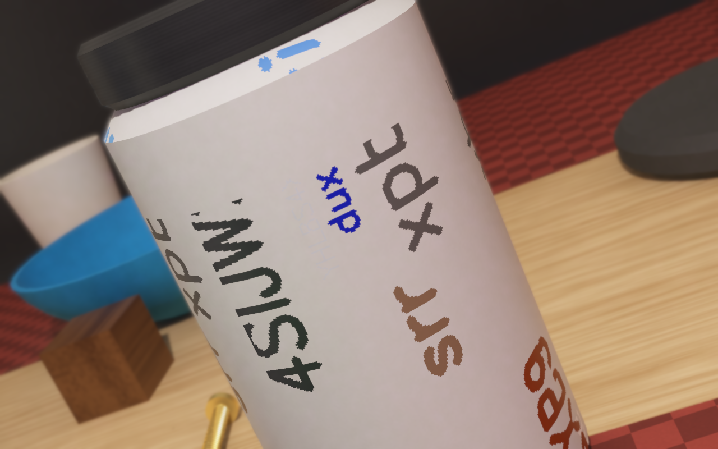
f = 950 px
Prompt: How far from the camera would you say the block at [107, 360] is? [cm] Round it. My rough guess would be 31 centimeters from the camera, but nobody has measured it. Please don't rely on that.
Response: 38 centimeters.

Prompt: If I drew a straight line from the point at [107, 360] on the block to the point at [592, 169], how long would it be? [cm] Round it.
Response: 22 centimeters.

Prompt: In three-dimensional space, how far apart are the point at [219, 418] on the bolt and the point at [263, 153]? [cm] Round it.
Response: 17 centimeters.

